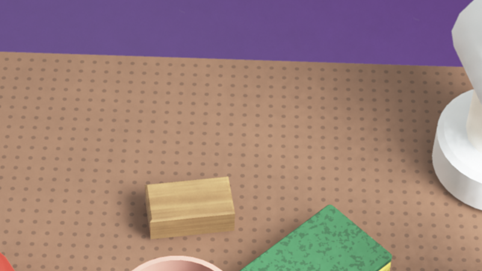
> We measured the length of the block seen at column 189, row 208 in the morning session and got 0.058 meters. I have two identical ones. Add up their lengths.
0.116 meters
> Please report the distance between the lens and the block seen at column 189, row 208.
approximately 1.036 meters
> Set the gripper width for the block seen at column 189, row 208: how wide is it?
approximately 0.037 meters
